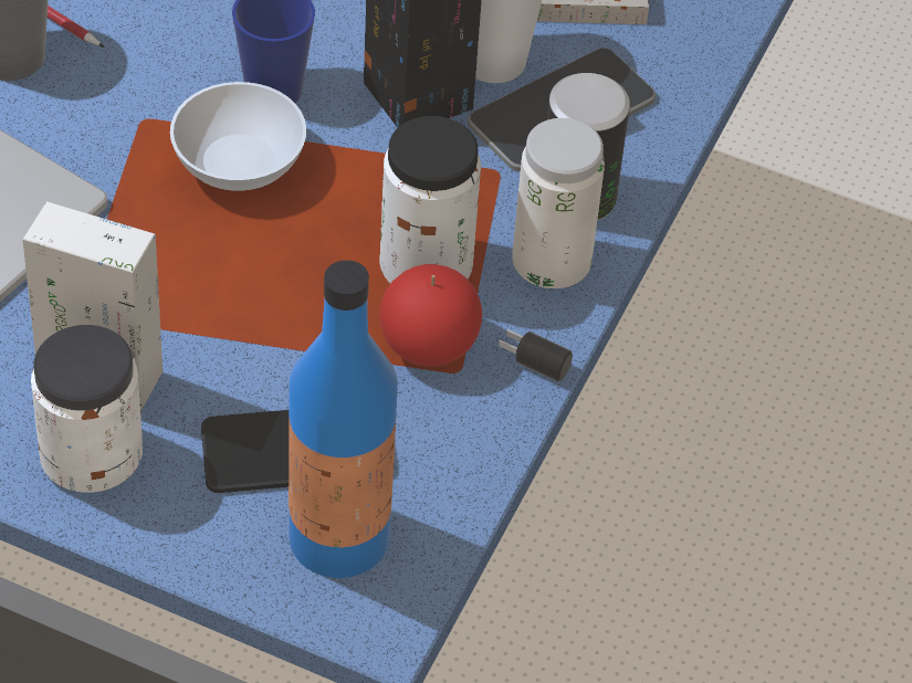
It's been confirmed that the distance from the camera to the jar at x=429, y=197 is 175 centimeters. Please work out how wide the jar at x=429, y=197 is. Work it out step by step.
Depth ≈ 175.0 cm (given)
Edges: (383, 198), (477, 202)
Span in pixels = √((477 − 383)² + (202 − 198)²) = 94 px
Focal length ≈ 2580 px
Actual span = depth × span in pixels ÷ focal length = 175.0 × 94 ÷ 2580 = 6.4 cm
